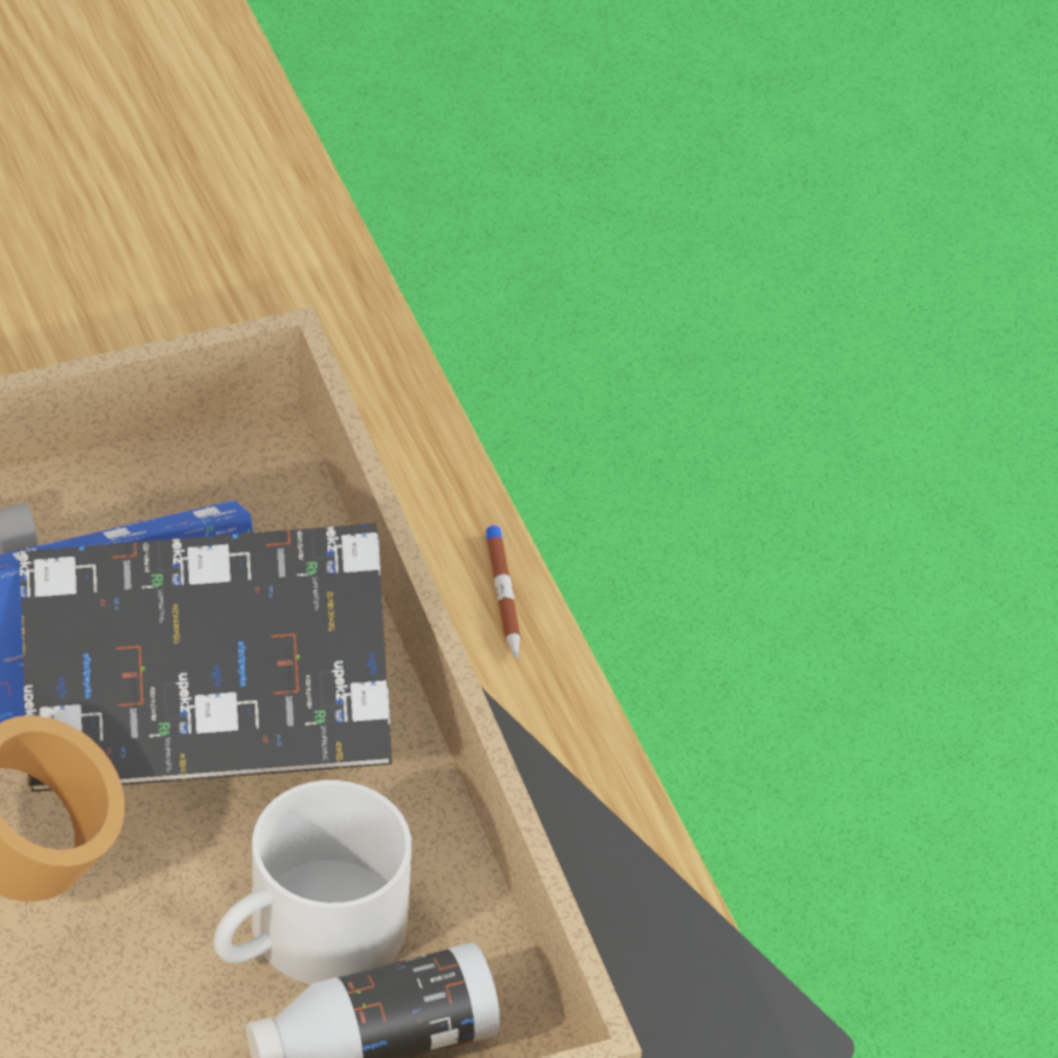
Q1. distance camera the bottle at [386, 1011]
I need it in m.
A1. 2.67 m.

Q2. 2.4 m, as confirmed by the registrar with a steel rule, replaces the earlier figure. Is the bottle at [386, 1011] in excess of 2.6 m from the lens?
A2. No.

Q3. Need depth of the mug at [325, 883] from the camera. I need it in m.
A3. 2.51 m.

